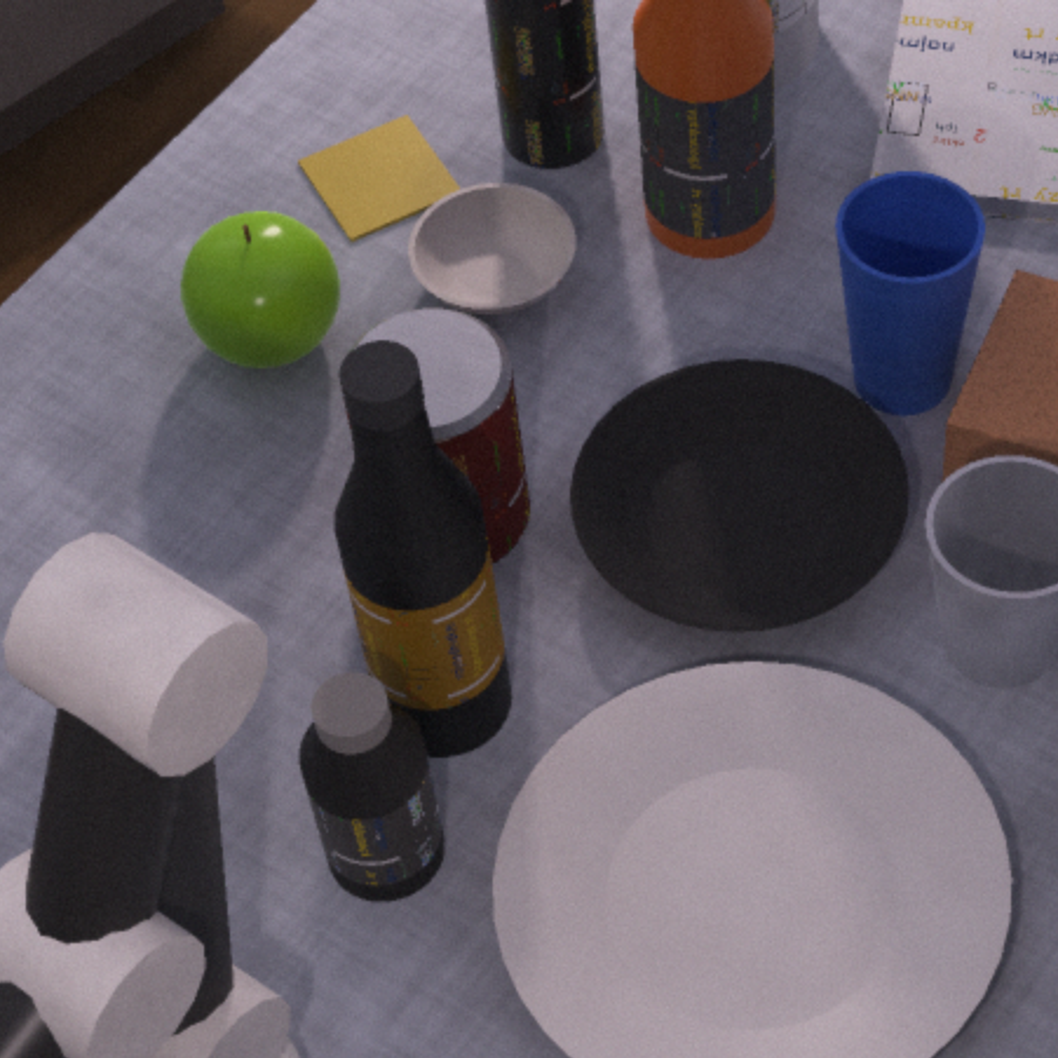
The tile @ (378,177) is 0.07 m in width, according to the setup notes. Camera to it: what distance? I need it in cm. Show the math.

Physical span = 7.0 cm (given)
Edge pixels: (324, 202), (435, 152)
Span in pixels = √((435 − 324)² + (202 − 152)²) = 122 px
Focal length ≈ 2720 px
Depth = focal length × physical span / span in pixels = 2720 × 7.0 / 122 = 156.1 cm
